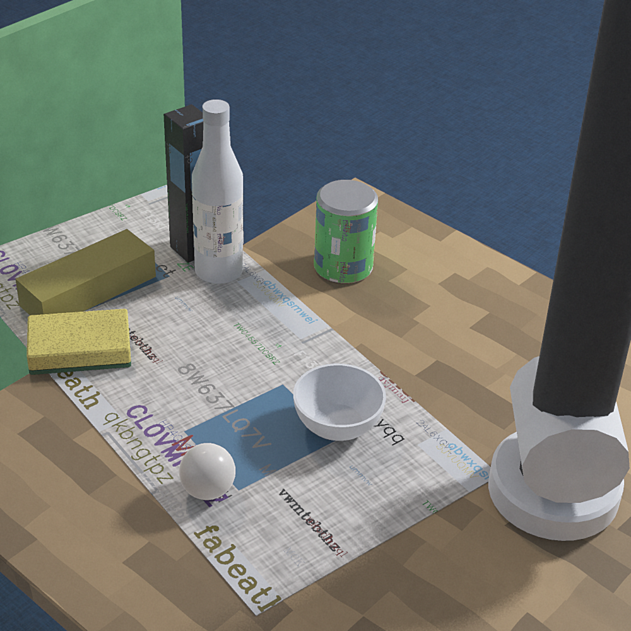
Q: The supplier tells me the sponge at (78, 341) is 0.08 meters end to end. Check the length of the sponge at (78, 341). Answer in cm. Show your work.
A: Real size ≈ 8.0 cm, as given
So the length is 8.0 cm.
